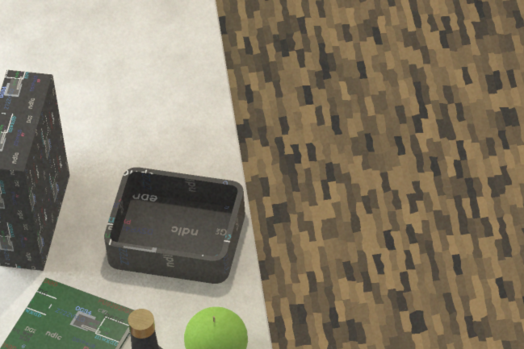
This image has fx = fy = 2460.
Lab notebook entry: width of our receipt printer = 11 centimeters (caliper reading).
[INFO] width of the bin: 17 centimeters.
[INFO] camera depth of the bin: 327 centimeters.
